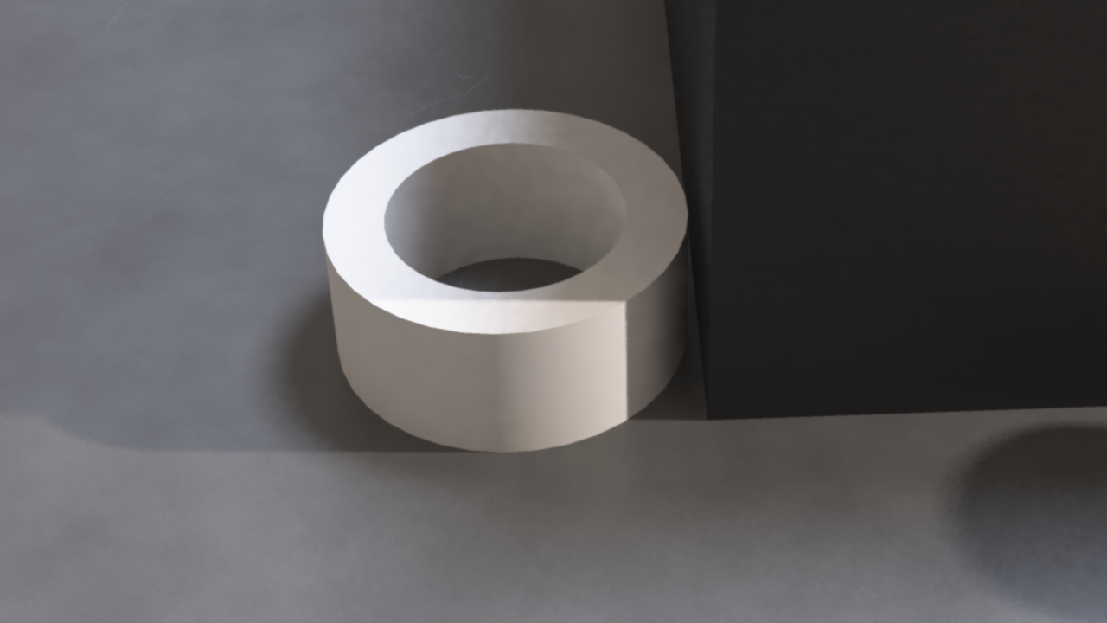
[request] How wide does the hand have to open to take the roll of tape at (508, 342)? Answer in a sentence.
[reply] The span of the roll of tape at (508, 342) from edge to edge is 110mm.
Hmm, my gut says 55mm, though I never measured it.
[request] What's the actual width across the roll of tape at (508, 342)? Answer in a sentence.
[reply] The width across the roll of tape at (508, 342) works out to 110mm.
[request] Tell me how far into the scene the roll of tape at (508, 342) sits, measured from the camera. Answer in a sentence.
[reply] The depth of the roll of tape at (508, 342) is 626mm.
